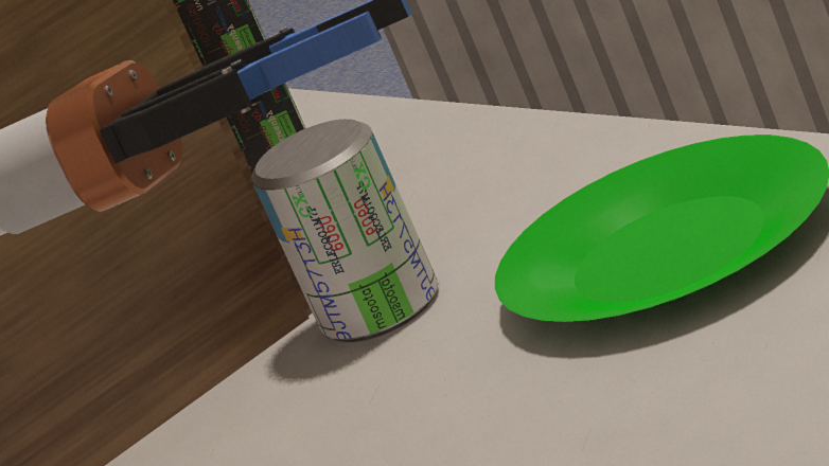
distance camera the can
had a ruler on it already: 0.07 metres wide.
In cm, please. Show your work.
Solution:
Physical span = 7.0 cm (your figure)
Endpoints: (288, 257), (403, 204)
Apparent span = √((403 - 288)² + (257 - 204)²) = 127 px
Focal length ≈ 3060 px
Distance = focal length · physical span / apparent span = 3060 · 7.0 / 127 = 168.7 cm
